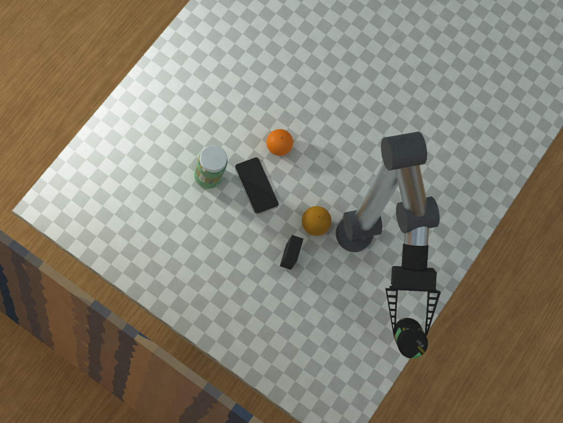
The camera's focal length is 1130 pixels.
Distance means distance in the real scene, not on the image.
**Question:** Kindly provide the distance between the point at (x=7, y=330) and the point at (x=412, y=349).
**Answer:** Straight line: 1.45 m.

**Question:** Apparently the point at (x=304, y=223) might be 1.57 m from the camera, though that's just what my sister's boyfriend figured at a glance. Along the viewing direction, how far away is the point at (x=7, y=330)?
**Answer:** Somewhere near 3.54 m.

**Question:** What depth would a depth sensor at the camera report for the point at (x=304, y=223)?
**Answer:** 3 m from the camera.

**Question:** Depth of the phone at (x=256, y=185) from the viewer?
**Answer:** 3.06 m, roughly.

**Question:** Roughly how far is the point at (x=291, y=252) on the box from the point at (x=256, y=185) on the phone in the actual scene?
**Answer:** My estimate is 0.24 m.

